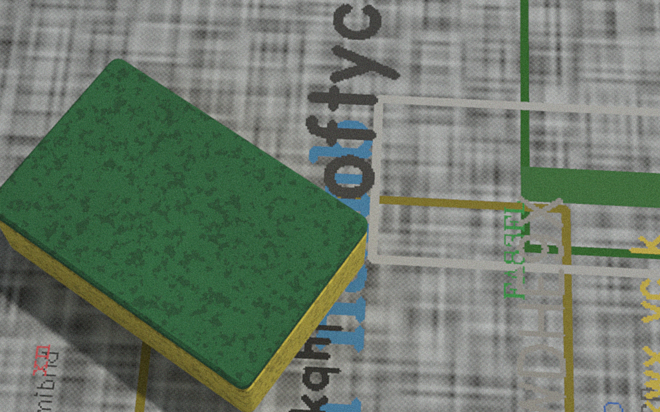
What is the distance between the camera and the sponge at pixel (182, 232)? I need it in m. roughly 0.426 m
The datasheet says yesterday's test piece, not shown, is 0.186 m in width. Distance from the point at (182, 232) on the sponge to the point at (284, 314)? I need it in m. roughly 0.044 m
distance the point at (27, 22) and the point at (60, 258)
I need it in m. roughly 0.118 m
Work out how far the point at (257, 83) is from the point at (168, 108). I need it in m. roughly 0.055 m
